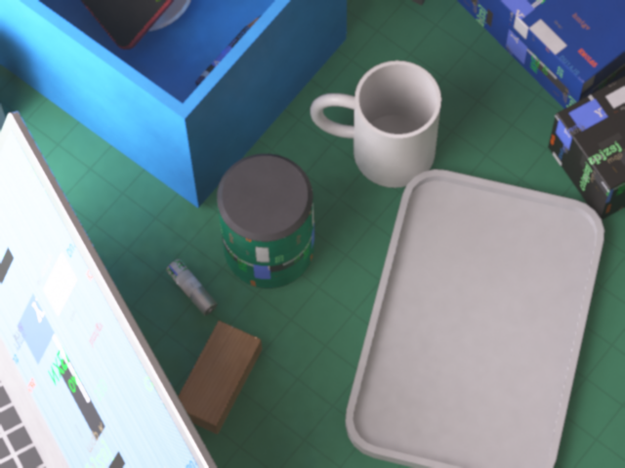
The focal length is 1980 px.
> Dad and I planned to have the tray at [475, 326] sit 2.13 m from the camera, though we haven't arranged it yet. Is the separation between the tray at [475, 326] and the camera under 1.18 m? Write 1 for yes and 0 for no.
0
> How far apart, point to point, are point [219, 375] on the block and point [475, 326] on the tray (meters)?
0.21
